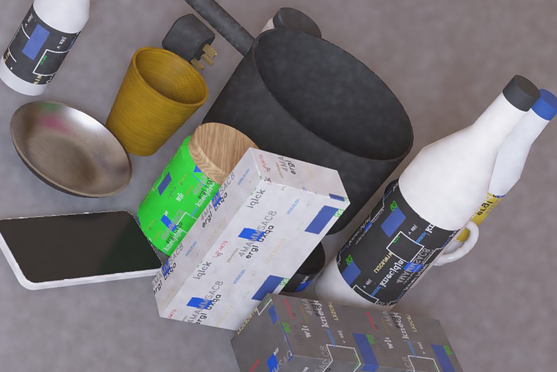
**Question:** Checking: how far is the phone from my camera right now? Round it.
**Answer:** I'd estimate 117 cm.

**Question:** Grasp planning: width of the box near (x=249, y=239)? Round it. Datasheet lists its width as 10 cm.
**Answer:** From what you told me, 10 cm.

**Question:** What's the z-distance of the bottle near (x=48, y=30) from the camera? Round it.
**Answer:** 126 cm.

